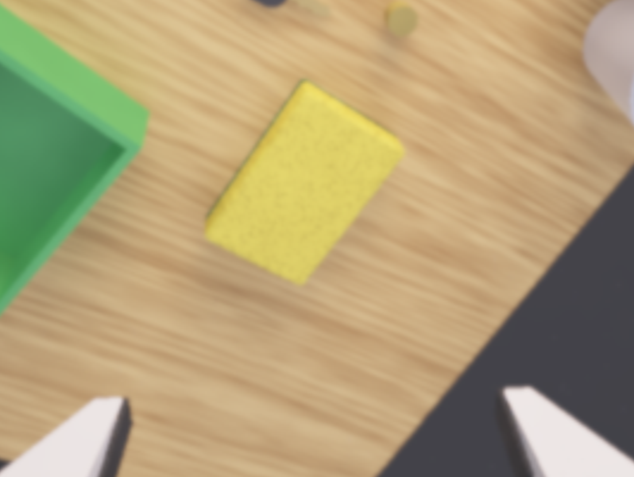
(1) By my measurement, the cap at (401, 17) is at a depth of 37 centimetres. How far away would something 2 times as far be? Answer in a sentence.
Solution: Going by the figure you gave, it's 74 centimetres.
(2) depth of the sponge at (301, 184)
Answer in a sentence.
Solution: It's 40 centimetres away.
